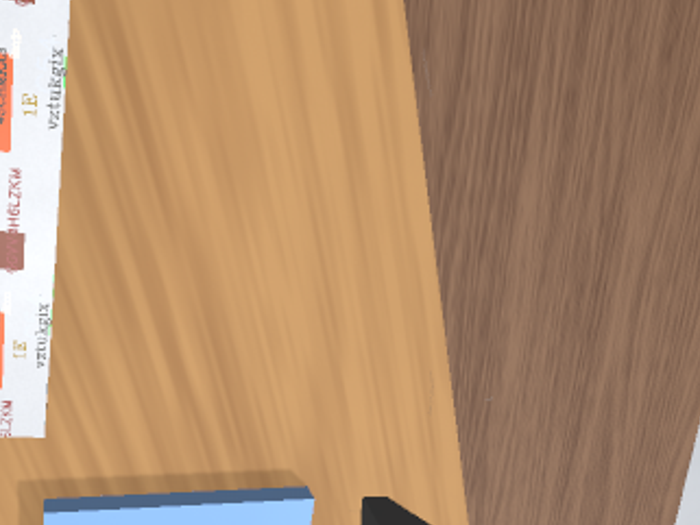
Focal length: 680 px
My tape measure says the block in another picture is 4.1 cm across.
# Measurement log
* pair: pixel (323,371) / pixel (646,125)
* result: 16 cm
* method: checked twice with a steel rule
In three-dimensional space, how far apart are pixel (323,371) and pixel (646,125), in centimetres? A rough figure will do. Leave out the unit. 16
